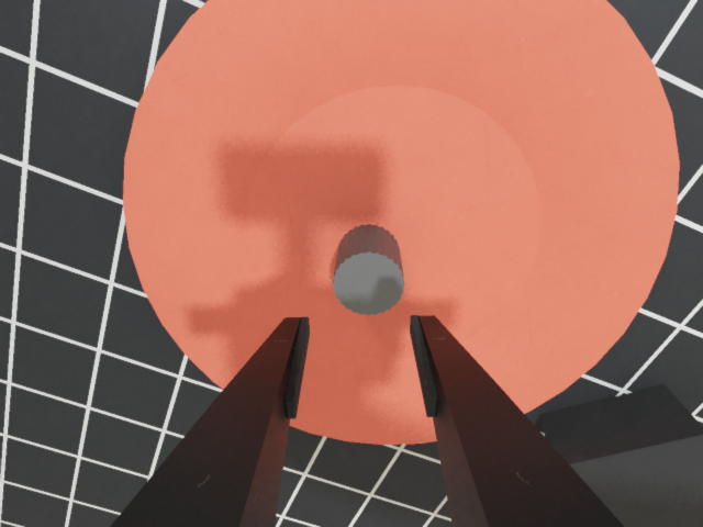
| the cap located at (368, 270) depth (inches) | 6.7 |
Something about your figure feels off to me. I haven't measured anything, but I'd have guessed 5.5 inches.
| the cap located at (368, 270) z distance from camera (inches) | 6.7 |
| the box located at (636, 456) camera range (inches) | 8.2 |
